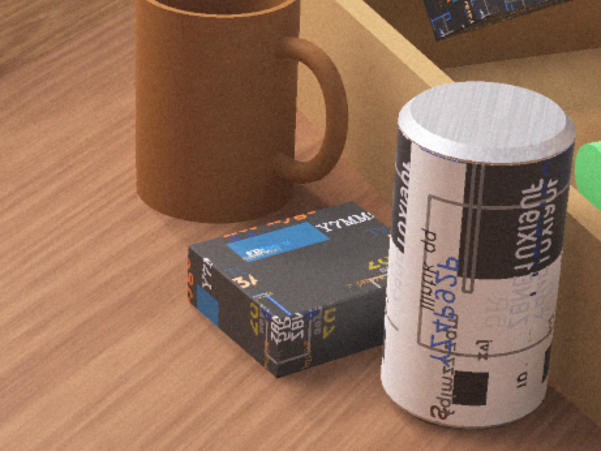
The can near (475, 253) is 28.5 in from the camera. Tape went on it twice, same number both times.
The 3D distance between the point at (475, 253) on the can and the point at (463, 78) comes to 13.5 in.
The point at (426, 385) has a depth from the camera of 29.8 in.
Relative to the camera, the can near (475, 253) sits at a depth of 28.5 in.
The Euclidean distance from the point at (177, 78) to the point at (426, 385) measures 8 in.
